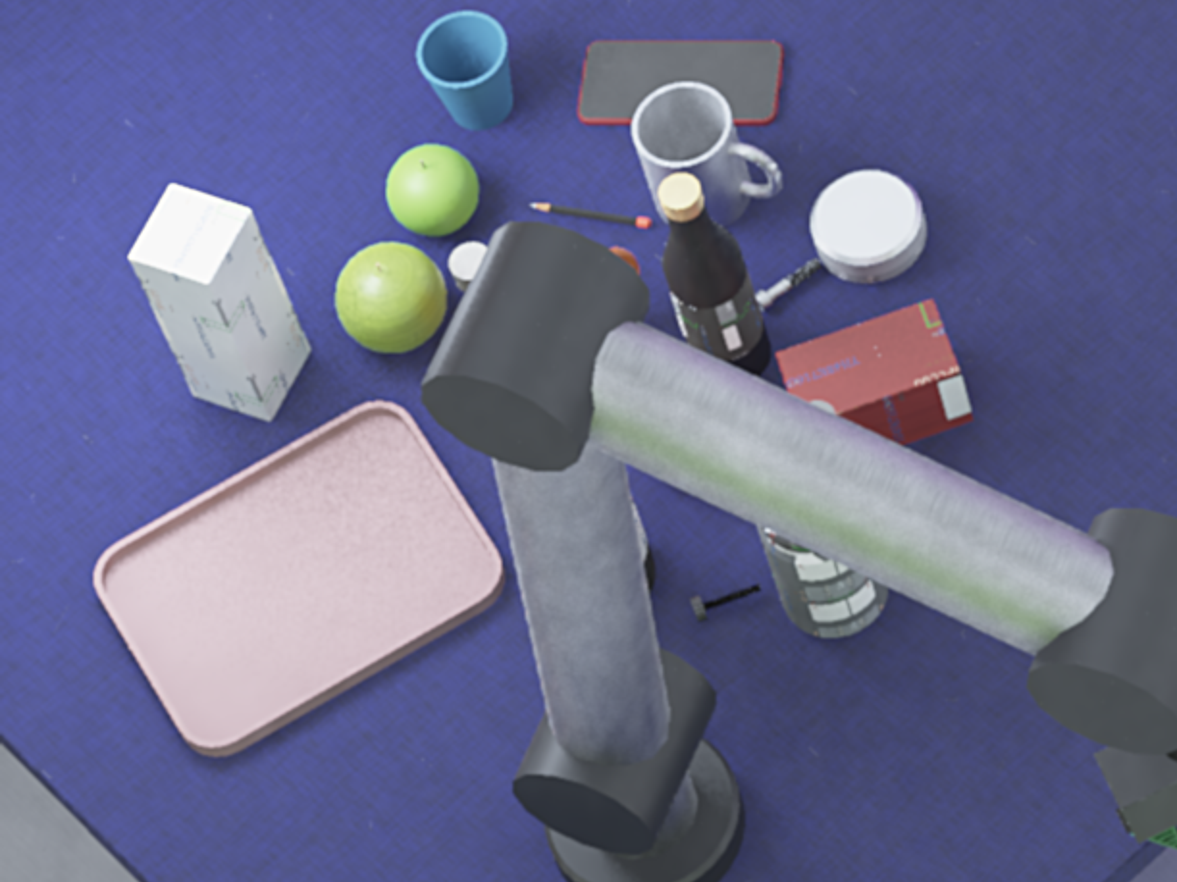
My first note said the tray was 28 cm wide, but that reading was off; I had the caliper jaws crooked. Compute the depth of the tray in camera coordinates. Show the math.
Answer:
Physical size ≈ 27.0 cm
Edge pixels: (142, 667), (455, 488)
Apparent size = √((455 - 142)² + (667 - 488)²) = 361 px
Focal length ≈ 6610 px
Distance from the camera = focal length × physical size / apparent size = 6610 × 27.0 / 361 = 494.4 cm
